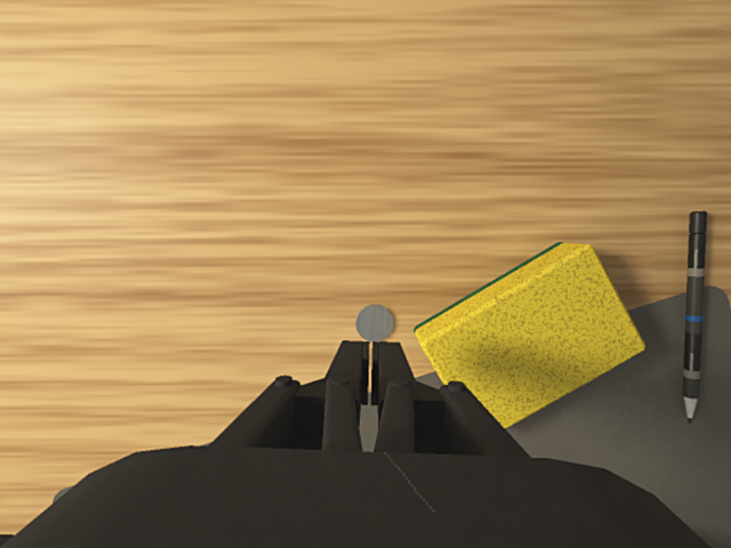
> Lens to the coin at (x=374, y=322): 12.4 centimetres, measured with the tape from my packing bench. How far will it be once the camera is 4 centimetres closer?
8.4 centimetres.
